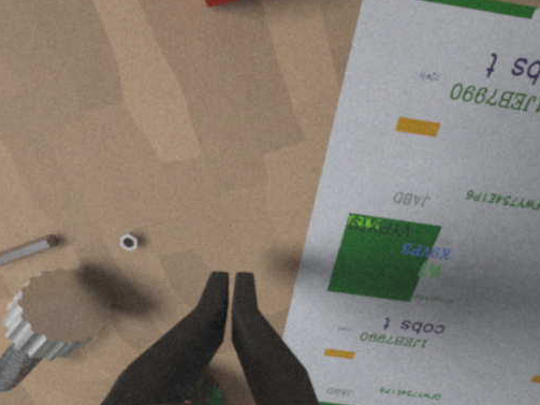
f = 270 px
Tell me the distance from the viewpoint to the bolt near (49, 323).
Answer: 4.9 inches
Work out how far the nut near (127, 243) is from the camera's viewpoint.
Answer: 6.1 inches
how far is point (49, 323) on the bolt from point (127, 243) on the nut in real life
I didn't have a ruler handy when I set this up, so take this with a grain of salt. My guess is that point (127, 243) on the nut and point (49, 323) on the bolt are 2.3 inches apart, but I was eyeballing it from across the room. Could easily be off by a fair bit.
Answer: 2.1 inches
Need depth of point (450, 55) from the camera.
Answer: 5.3 inches
